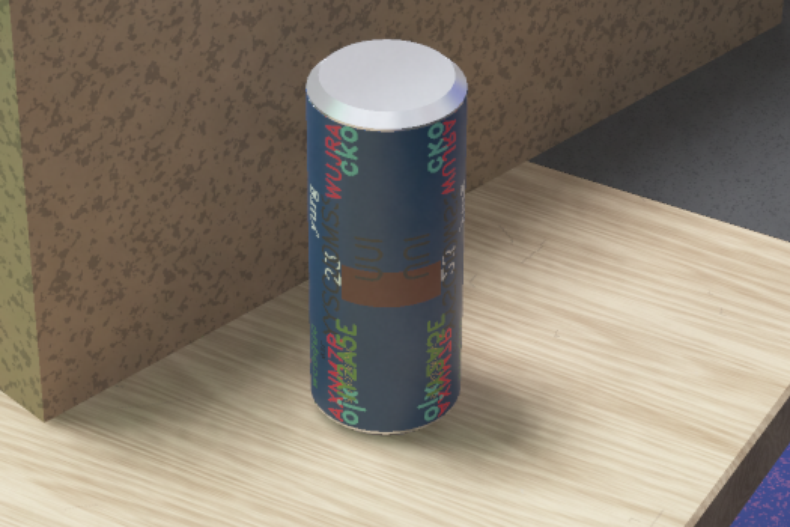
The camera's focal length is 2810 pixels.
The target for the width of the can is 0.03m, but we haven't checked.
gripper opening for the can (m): 0.05
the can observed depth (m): 0.93
